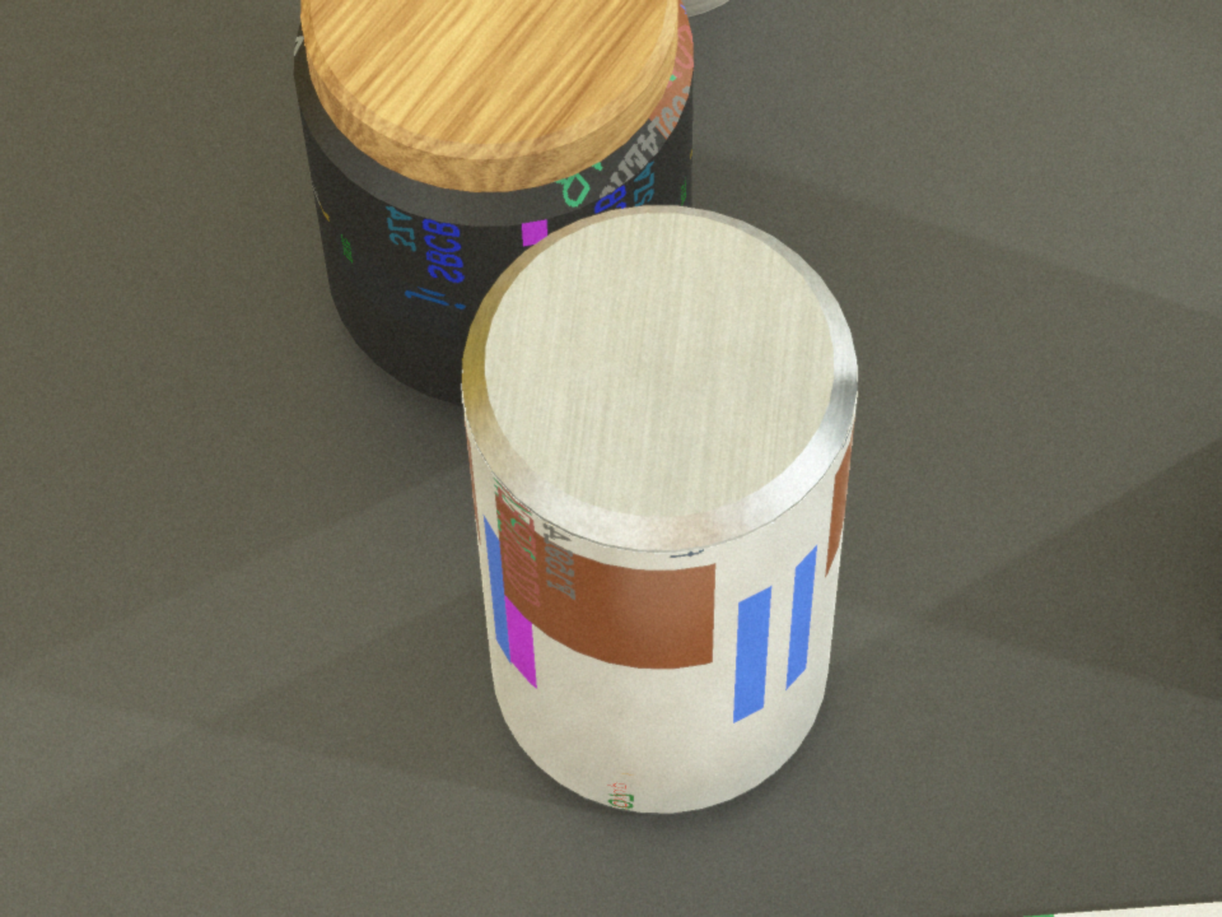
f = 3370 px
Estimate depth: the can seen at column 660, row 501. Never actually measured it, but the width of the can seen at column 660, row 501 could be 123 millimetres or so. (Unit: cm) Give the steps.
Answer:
Real size ≈ 6.3 cm
Endpoints: (475, 510), (844, 510)
Size in the image = 844 - 475 = 369 px
Depth = focal length * real size / size in the image = 3370 * 6.3 / 369 = 57.5 cm
